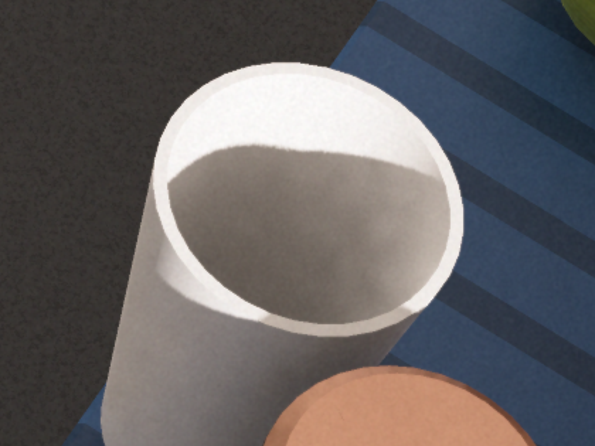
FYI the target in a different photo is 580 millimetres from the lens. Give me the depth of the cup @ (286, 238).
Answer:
805 millimetres.
